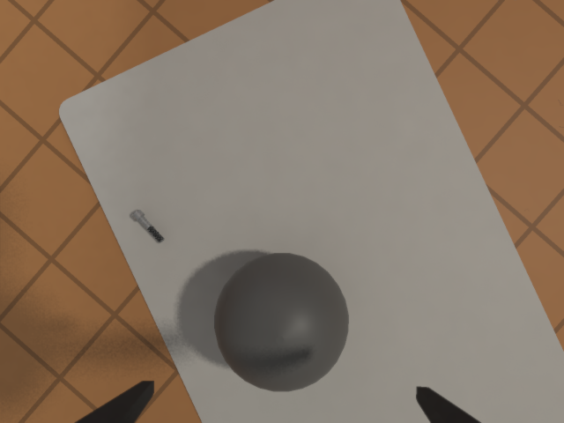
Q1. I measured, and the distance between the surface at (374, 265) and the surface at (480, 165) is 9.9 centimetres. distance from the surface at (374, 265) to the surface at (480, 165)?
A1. From what you told me, 9.9 centimetres.

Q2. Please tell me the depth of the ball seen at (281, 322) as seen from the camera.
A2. 21.4 centimetres.

